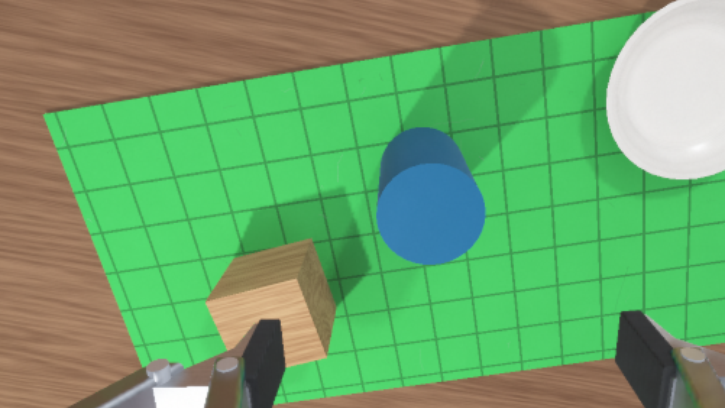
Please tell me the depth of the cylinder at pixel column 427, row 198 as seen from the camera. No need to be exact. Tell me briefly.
Somewhere near 21 cm.
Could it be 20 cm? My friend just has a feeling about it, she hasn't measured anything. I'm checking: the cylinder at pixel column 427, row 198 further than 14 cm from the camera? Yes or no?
Yes
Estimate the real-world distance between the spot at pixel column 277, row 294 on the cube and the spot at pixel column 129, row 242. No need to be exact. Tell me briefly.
About 11 cm.
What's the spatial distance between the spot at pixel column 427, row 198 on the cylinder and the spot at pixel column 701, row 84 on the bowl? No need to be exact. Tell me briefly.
About 17 cm, straight-line.
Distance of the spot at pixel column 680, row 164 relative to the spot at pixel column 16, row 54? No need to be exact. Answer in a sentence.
That's roughly 36 cm.
